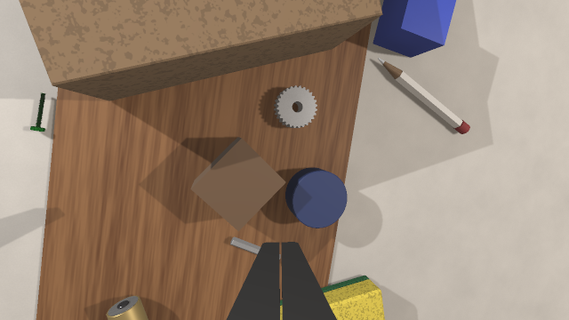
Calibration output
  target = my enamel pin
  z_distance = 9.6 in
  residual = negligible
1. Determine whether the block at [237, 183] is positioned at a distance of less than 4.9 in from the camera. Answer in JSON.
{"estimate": false}
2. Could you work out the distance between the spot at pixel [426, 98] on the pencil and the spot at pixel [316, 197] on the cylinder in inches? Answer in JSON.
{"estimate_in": 5}
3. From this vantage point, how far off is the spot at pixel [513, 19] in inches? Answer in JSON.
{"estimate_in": 10.3}
